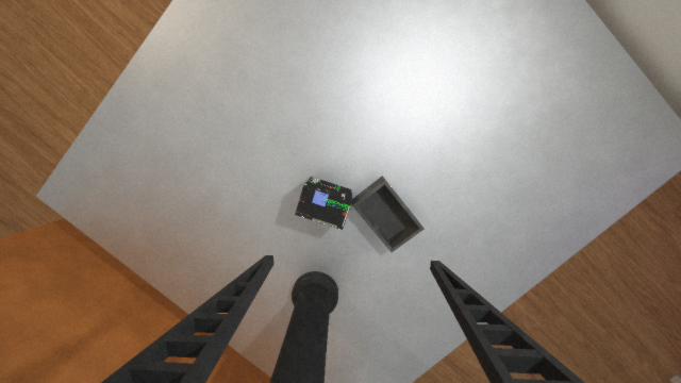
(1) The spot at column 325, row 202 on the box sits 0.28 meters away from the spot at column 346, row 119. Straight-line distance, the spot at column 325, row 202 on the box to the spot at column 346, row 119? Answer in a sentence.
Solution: The segment joining the spot at column 325, row 202 on the box and the spot at column 346, row 119 has a length of 0.28 meters.
